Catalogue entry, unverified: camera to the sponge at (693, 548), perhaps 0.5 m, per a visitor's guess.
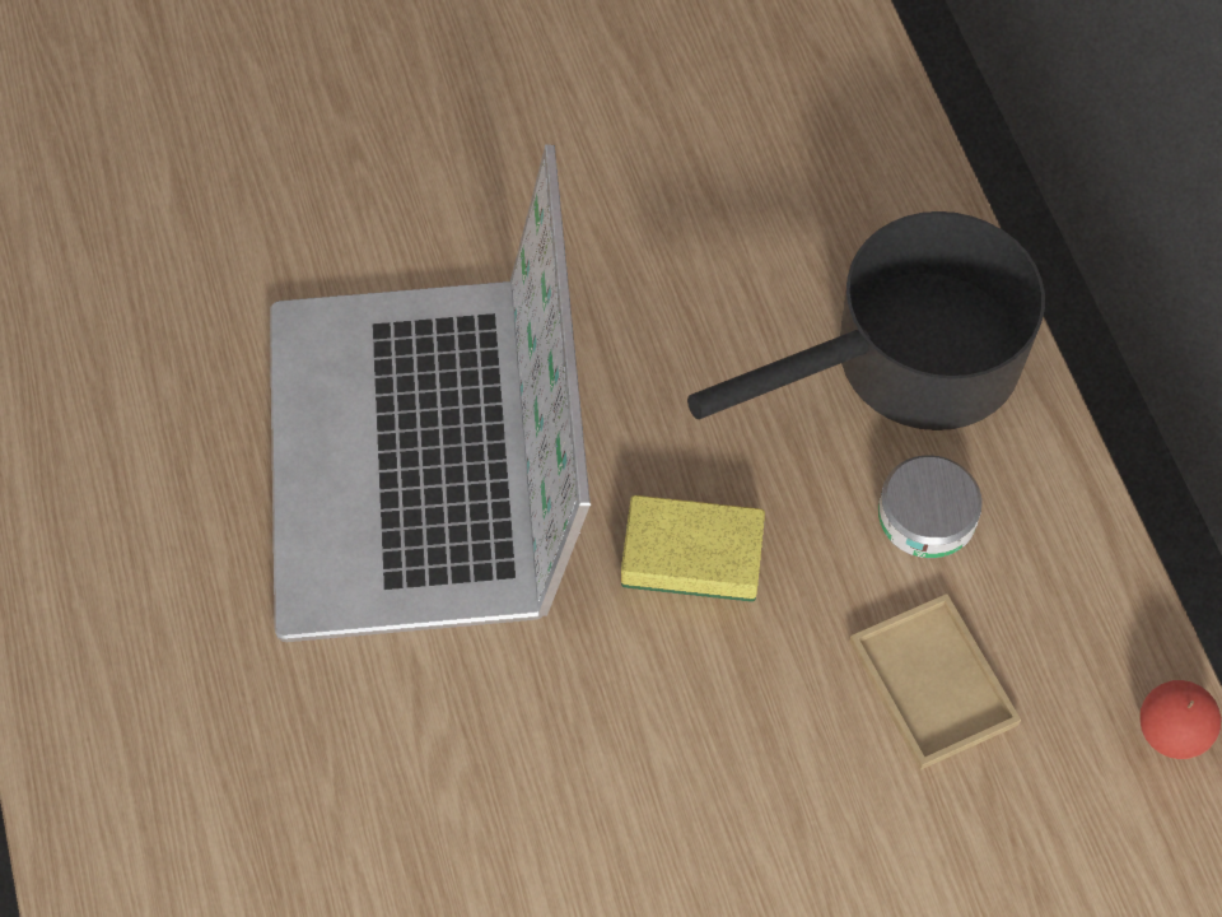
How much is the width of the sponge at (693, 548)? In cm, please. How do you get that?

Depth: about 166.9 cm
Opposite edges: (687, 593), (697, 502)
Apparent size = sqrt((697 - 687)^2 + (593 - 502)^2) = 92 px
Focal length: about 1980 px
Actual size = depth * apparent size / focal length = 166.9 * 92 / 1980 = 7.8 cm
